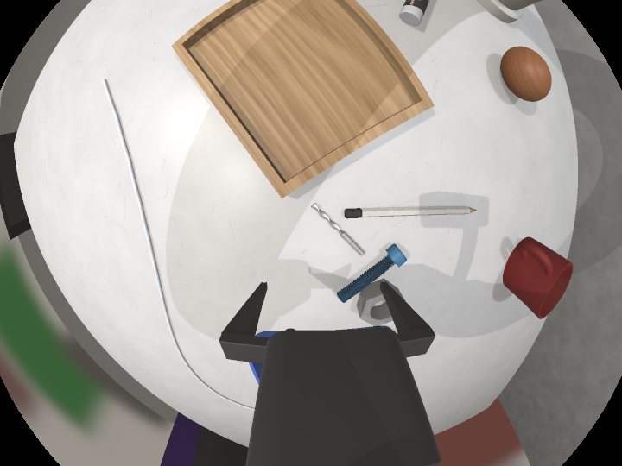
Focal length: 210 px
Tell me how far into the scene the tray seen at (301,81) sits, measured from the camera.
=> Close to 4.9 inches.
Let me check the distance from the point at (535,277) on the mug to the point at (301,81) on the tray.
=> Around 11.8 inches.
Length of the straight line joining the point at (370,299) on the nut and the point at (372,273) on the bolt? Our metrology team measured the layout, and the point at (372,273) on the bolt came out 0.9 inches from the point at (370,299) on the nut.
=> That's given as 0.9 inches.
